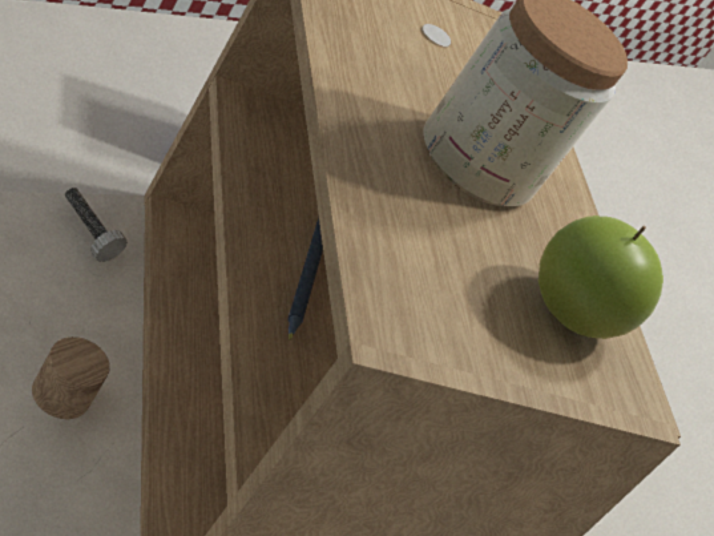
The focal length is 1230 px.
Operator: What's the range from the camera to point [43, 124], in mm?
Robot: Roughly 1077 millimetres
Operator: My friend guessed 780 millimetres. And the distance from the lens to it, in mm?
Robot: Roughly 1077 millimetres
